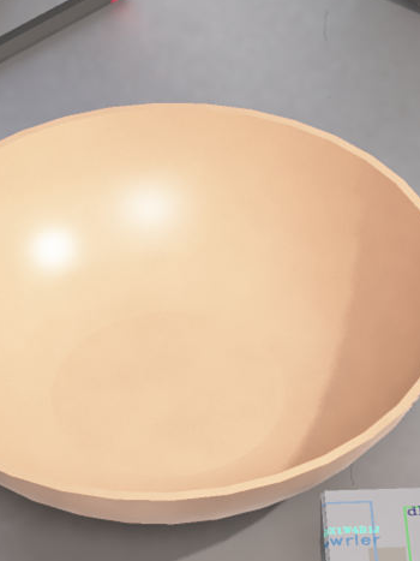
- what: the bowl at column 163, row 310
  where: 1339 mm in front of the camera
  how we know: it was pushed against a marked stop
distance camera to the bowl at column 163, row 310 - 1339 mm.
